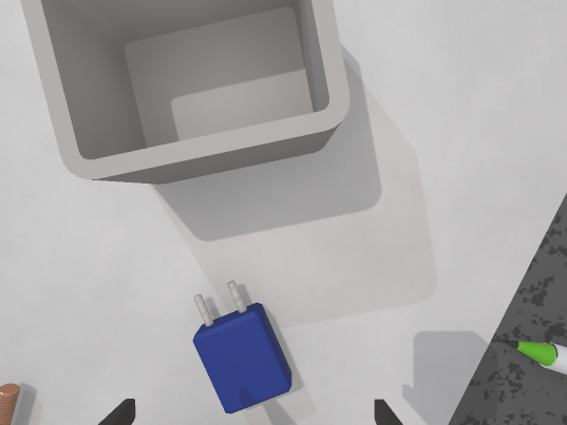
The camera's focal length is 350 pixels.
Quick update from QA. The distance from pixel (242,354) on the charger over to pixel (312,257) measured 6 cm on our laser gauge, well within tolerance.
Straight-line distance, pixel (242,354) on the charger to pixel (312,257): 6 cm.
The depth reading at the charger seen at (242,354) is 17 cm.
